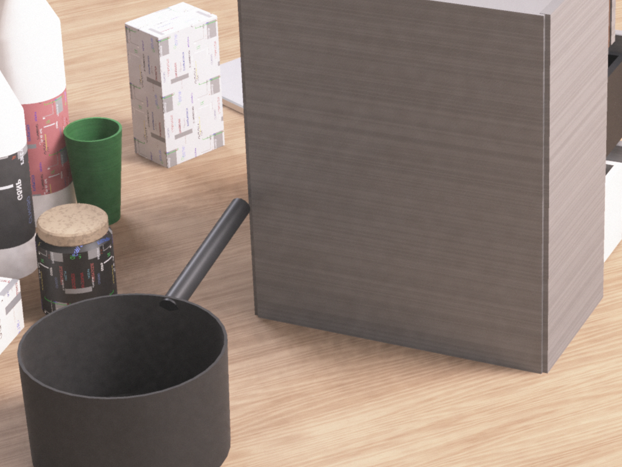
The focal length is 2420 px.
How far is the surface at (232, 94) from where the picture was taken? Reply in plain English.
The depth of the surface at (232, 94) is 3.06 m.
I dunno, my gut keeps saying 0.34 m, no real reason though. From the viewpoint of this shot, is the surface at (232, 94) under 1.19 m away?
no
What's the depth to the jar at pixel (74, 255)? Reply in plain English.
The z-distance from the camera to the jar at pixel (74, 255) is 2.52 m.
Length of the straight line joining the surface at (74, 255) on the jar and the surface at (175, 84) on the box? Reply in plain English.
The vector from the surface at (74, 255) on the jar to the surface at (175, 84) on the box has a length of 0.4 m.
